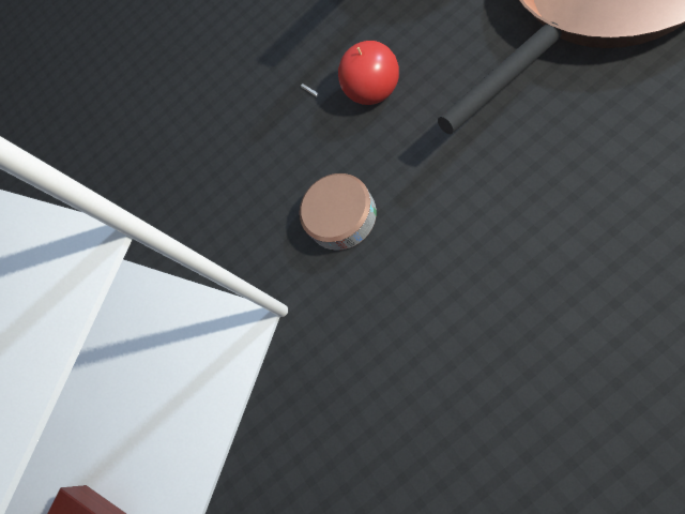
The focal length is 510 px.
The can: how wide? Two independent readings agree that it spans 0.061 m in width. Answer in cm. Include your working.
True span = 6.1 cm (your figure)
There's nothing to calculate: the width is 6.1 cm.
